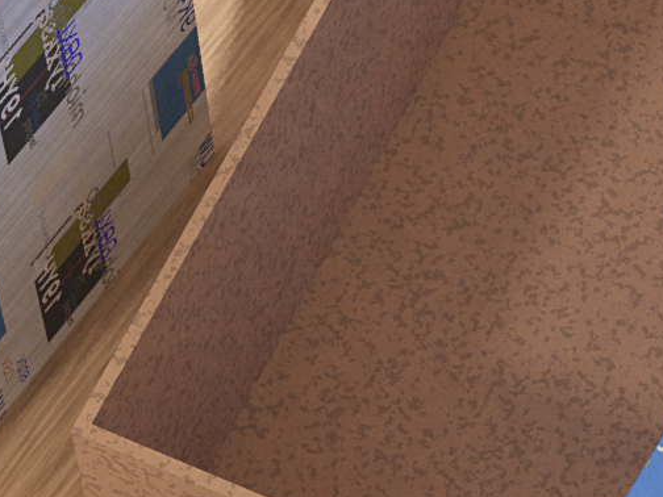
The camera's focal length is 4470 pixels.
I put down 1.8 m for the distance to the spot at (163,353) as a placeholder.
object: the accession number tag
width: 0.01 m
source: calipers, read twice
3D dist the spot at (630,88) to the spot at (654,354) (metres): 0.13
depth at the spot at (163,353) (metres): 1.68
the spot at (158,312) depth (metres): 1.65
